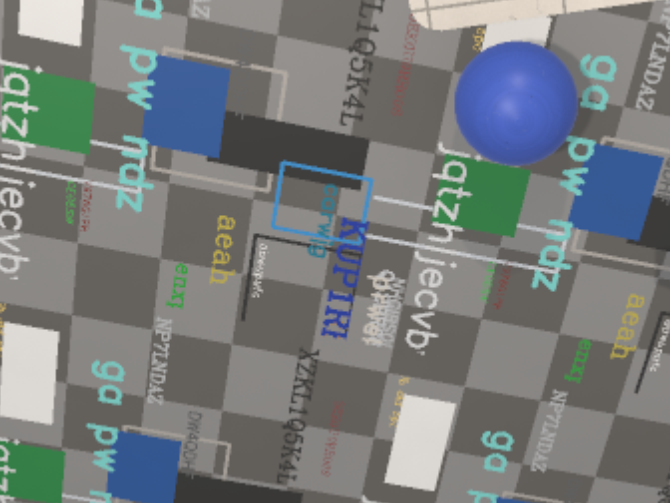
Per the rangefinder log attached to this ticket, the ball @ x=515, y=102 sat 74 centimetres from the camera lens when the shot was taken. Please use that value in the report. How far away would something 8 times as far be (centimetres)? 592
